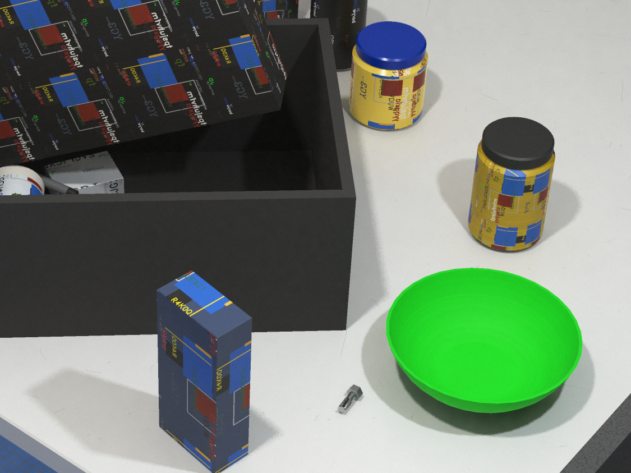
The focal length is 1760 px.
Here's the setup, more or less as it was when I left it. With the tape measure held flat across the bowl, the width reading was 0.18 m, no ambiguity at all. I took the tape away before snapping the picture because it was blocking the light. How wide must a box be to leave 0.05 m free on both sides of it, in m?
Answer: 0.28 m
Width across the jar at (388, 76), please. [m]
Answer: 0.08 m
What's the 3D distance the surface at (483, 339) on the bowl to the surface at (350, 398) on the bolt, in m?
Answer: 0.16 m
